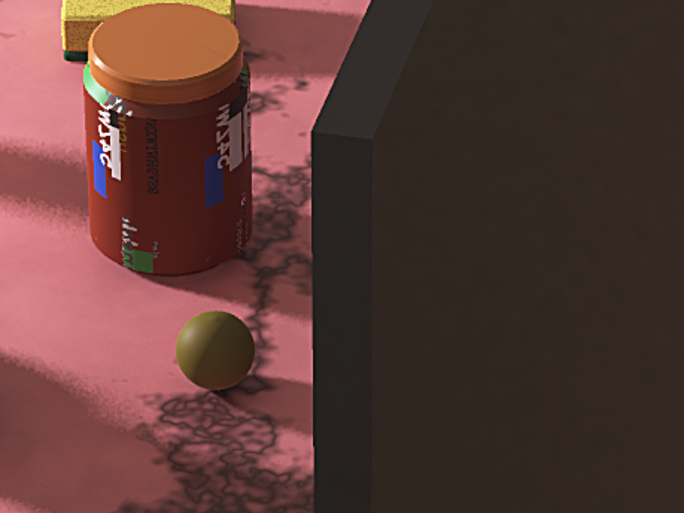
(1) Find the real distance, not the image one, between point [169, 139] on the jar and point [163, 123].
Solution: 0.01 m
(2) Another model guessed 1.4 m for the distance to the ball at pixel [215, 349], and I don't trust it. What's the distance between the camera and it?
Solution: 2.07 m
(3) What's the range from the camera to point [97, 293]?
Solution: 2.16 m
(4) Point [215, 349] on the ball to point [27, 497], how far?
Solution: 0.12 m
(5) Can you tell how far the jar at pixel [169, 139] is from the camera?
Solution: 2.12 m
